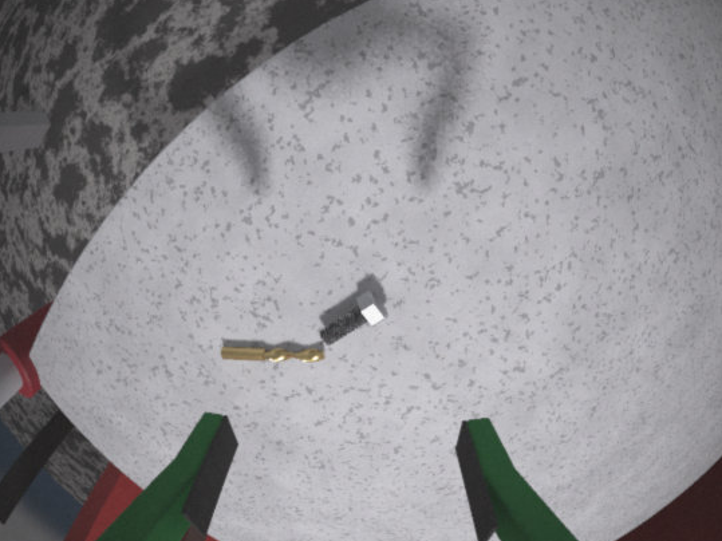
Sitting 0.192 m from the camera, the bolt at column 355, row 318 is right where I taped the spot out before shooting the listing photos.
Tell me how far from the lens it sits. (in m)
0.192 m
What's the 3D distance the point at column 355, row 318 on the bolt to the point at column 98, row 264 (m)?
0.21 m
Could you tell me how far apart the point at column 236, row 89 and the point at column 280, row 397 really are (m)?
0.216 m
